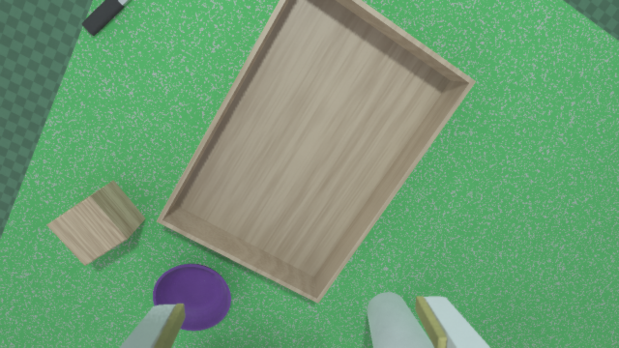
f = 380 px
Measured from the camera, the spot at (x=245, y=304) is 45cm away.
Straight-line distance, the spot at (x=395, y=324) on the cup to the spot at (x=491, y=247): 15cm.
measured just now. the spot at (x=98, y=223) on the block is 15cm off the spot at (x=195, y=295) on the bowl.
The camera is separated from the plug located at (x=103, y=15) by 37cm.
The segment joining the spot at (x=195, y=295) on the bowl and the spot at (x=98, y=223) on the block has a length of 15cm.
